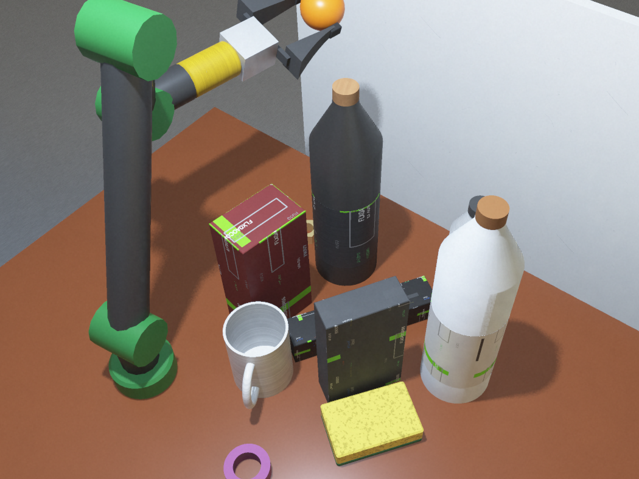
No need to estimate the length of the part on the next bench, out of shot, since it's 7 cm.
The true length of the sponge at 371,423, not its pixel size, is 10.7 cm.
